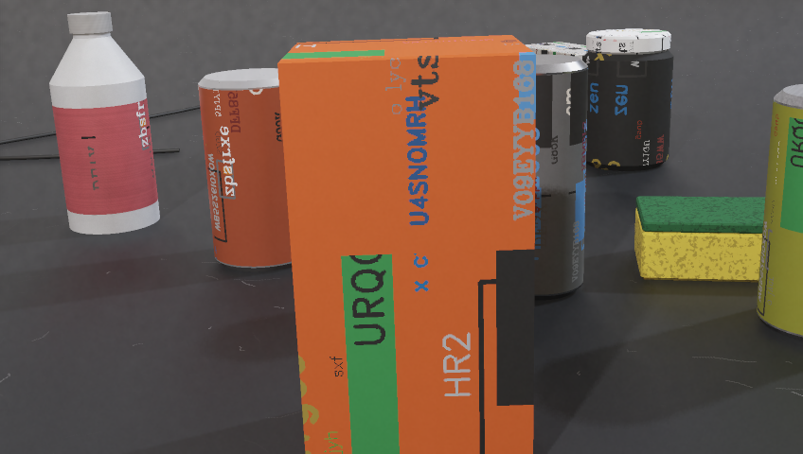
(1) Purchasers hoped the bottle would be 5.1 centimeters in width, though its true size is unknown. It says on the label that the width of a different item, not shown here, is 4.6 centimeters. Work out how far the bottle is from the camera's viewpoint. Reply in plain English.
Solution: Somewhere near 67.5 centimeters.
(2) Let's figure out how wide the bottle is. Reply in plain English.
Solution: 6.6 centimeters wide.
